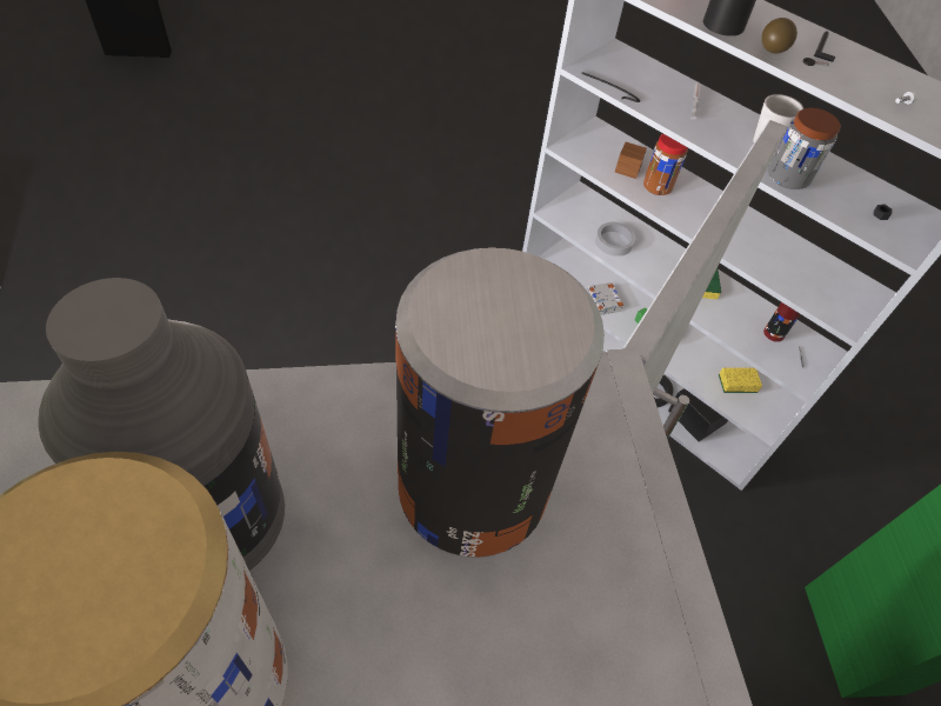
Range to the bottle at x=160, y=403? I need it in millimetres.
209 millimetres
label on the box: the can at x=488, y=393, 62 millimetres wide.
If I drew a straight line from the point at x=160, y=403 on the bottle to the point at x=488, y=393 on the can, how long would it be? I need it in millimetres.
96 millimetres
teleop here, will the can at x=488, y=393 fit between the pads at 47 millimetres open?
No
